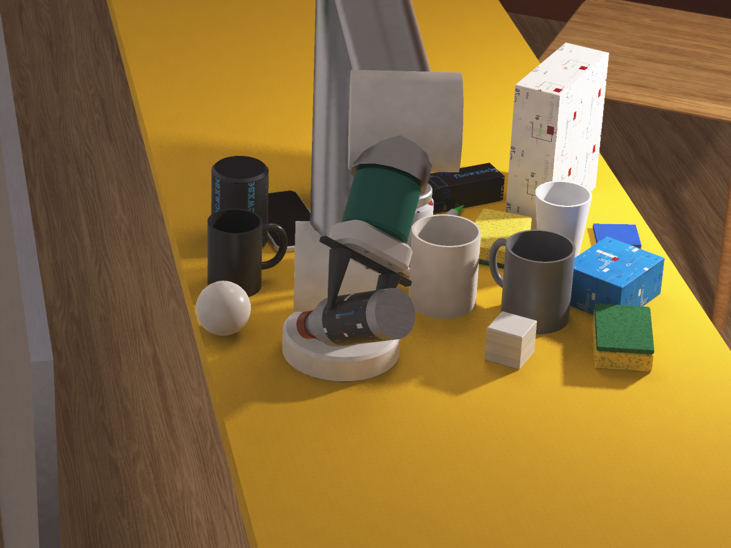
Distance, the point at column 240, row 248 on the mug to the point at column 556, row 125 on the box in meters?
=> 0.46
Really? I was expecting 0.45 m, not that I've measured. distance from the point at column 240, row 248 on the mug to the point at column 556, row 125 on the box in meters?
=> 0.46
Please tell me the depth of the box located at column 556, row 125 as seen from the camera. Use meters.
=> 2.86
